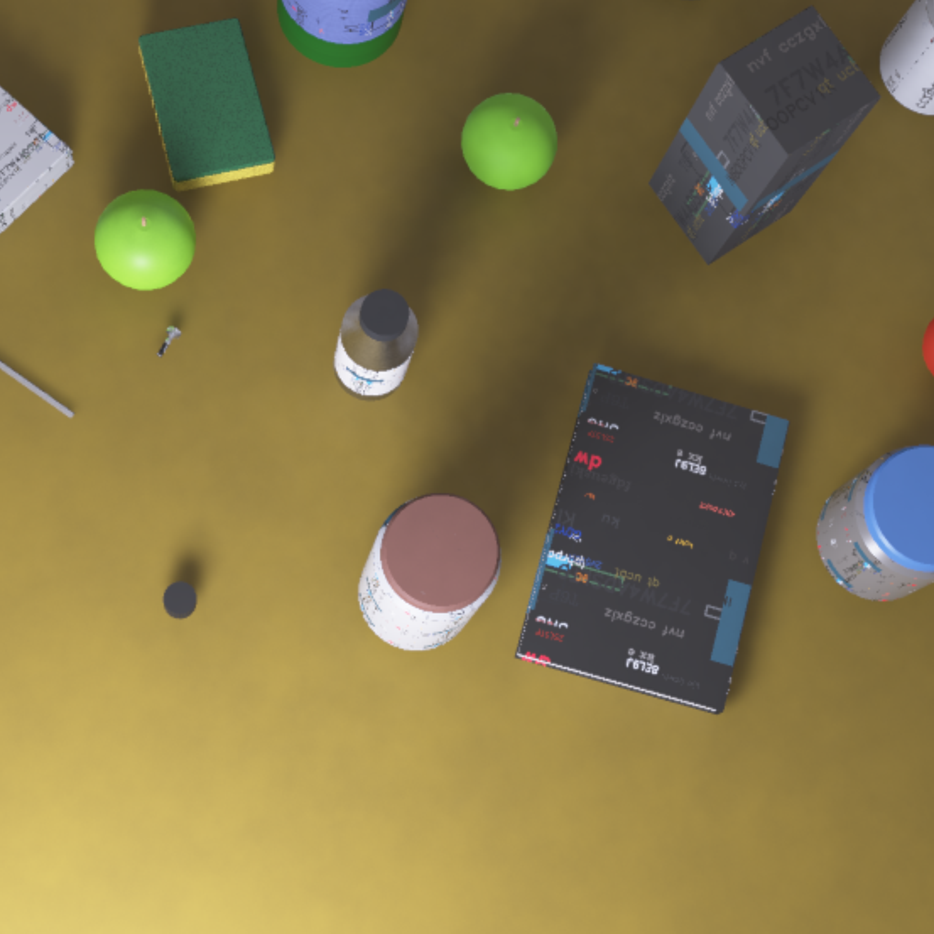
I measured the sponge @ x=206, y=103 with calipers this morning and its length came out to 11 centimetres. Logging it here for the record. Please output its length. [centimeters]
11 centimetres.
